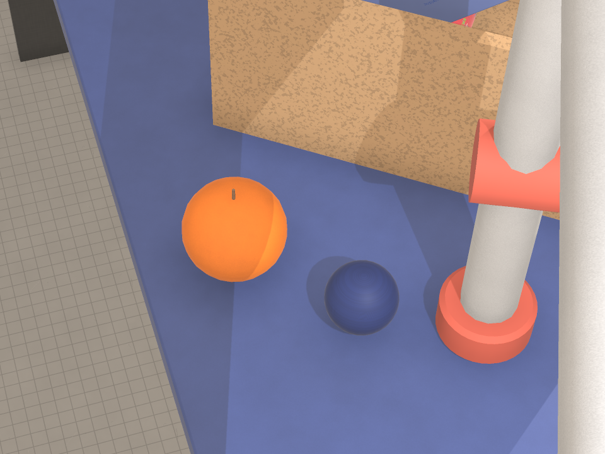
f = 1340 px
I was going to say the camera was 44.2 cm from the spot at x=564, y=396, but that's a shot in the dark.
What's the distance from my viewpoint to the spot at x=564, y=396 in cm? 50.7 cm.
